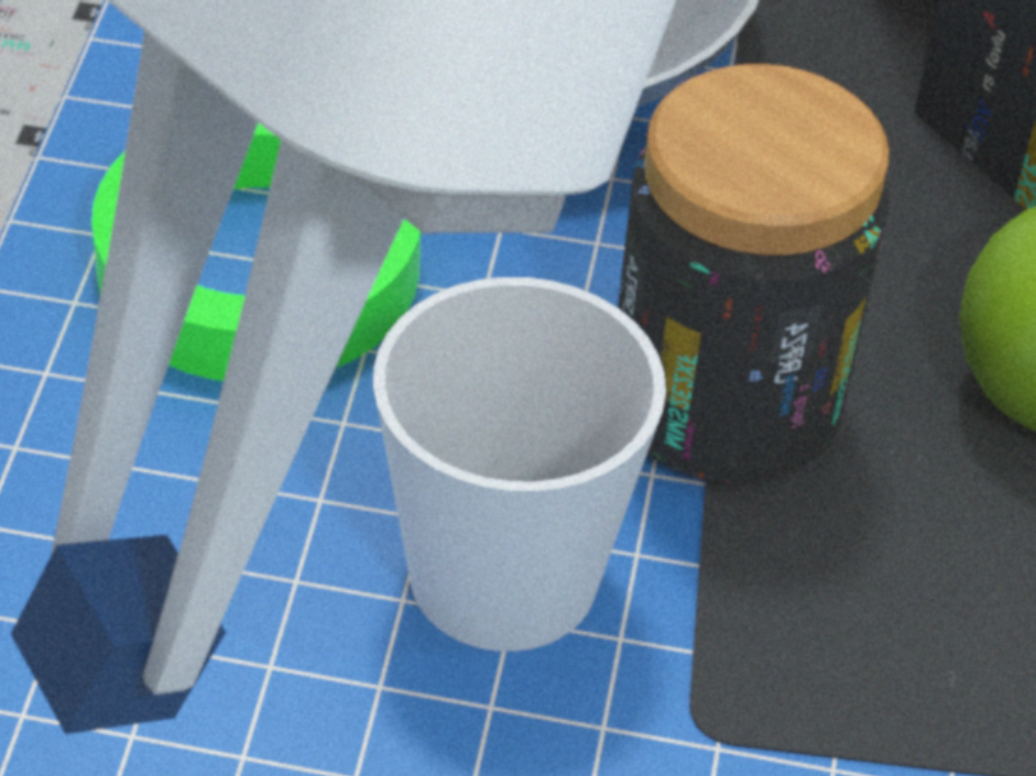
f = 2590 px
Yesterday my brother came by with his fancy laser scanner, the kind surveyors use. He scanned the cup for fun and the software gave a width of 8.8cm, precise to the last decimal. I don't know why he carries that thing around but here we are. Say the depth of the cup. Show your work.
Actual span ≈ 8.8 cm, as given
Endpoints: (378, 414), (626, 503)
Span in pixels = √((626 − 378)² + (503 − 414)²) = 263 px
Depth = focal length × actual span / span in pixels = 2590 × 8.8 / 263 = 86.7 cm
